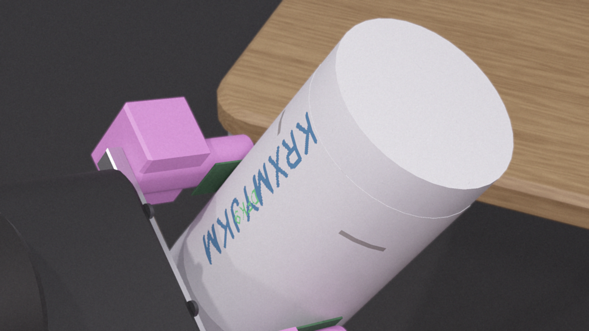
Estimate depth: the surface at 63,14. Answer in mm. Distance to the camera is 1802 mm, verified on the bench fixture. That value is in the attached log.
1802 mm
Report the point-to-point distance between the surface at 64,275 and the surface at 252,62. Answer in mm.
646 mm
